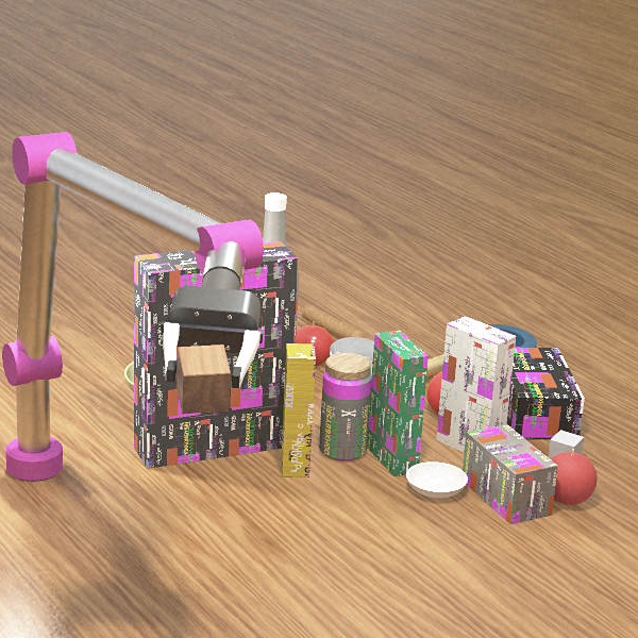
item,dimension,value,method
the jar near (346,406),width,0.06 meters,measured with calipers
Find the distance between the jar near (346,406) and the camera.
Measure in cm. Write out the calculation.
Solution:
Real span ≈ 6.0 cm, as given
Opposite edges: (321, 405), (369, 408)
Apparent span = sqrt((369 - 321)^2 + (408 - 405)^2) = 48 px
Focal length ≈ 1610 px
Depth = focal length * real span / apparent span = 1610 * 6.0 / 48 = 201.2 cm
